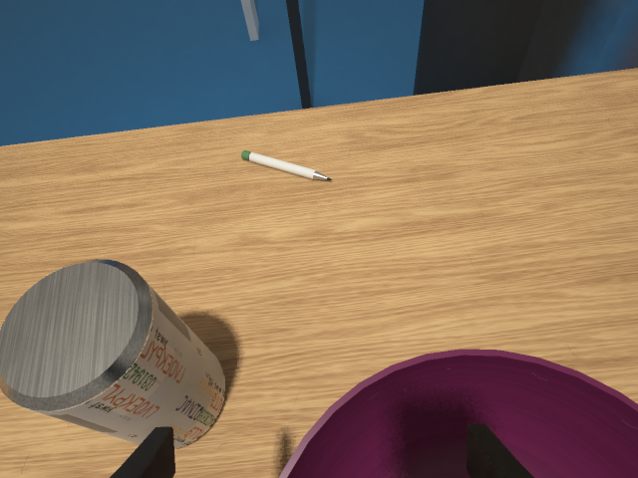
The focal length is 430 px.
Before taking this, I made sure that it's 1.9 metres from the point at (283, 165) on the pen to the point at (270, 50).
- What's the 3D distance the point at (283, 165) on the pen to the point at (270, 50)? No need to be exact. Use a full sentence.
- From the point at (283, 165) on the pen to the point at (270, 50) it is 1.9 metres.
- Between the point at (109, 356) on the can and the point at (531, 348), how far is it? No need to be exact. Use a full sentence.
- The point at (109, 356) on the can and the point at (531, 348) are 0.24 metres apart.
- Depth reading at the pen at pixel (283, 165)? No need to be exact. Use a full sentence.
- Measured from the camera, the pen at pixel (283, 165) is 0.36 metres away.
